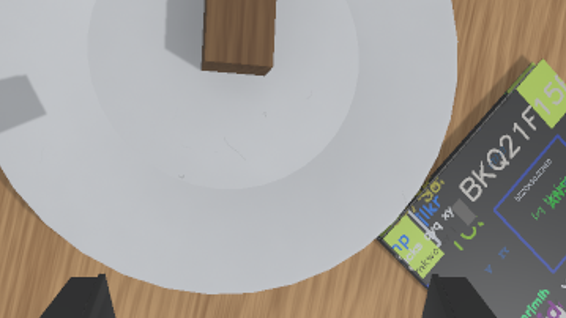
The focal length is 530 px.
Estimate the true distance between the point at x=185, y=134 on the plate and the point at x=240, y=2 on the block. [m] 0.071
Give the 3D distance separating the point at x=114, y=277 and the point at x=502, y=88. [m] 0.242
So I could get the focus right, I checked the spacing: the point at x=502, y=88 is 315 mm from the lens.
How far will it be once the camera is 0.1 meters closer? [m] 0.215
